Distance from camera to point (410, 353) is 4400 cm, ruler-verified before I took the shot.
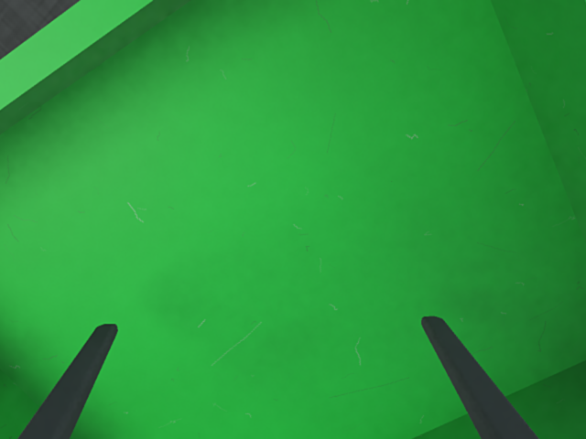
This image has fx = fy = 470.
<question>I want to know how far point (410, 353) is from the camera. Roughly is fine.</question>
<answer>Roughly 17 cm. The 4400 cm figure must have the wrong number or unit.</answer>
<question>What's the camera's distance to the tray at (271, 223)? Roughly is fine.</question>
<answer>15 cm</answer>
